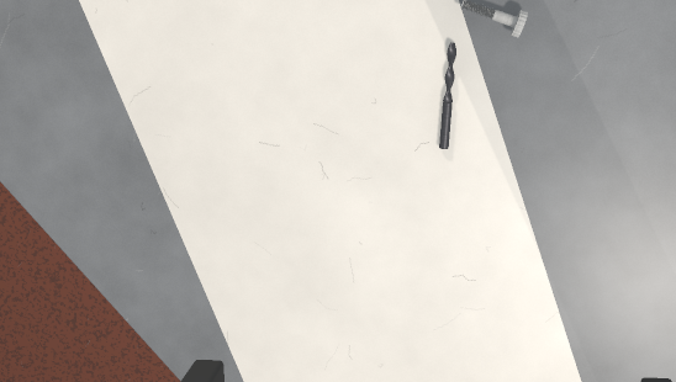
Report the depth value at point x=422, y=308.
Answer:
385 millimeters.
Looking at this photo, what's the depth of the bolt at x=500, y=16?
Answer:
323 millimeters.
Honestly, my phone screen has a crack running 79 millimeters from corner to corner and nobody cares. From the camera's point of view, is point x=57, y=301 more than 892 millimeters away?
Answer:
Yes.
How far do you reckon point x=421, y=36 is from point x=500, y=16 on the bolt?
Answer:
46 millimeters.
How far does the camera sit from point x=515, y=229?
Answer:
361 millimeters.
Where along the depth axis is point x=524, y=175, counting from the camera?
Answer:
353 millimeters.
